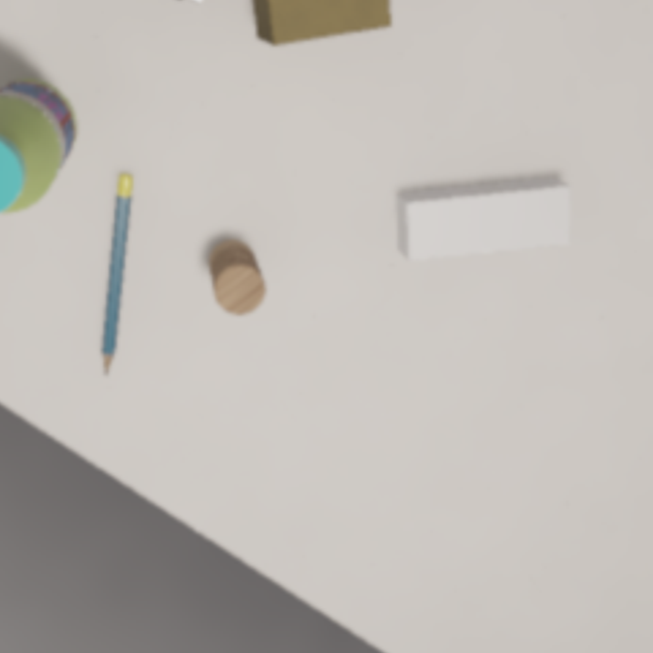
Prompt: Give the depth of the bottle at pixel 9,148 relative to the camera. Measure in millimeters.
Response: 357 mm

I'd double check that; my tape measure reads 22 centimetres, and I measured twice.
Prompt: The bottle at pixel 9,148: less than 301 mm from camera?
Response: Yes

